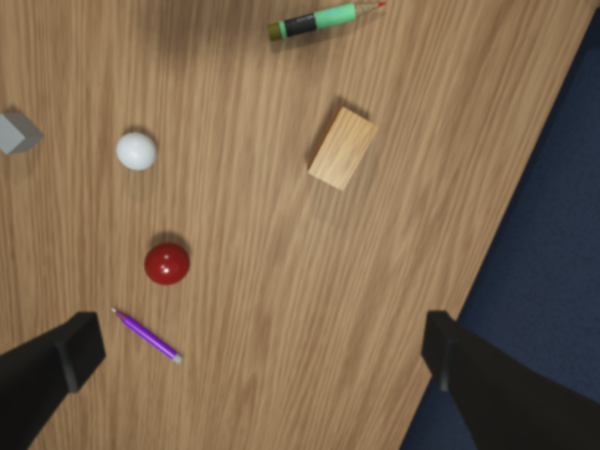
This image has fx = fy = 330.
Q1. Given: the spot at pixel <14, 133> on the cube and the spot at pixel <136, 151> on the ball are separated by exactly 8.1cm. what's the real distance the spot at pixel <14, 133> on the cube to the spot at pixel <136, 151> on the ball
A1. 8.1cm, as you mentioned.

